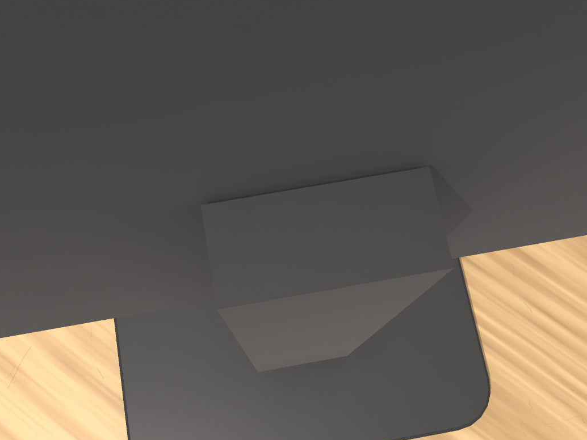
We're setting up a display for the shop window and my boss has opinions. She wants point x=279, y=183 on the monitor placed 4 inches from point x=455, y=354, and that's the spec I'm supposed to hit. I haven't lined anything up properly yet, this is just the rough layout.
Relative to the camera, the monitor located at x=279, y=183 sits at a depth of 6.3 inches.
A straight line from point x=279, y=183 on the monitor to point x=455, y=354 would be 11.5 inches long.
